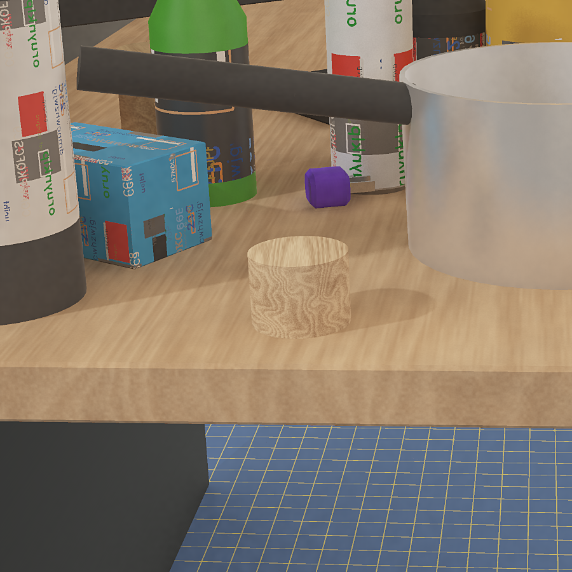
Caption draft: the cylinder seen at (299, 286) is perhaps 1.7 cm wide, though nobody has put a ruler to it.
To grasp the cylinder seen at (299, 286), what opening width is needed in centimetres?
4.7 cm
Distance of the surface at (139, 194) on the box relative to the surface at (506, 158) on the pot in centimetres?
20 cm
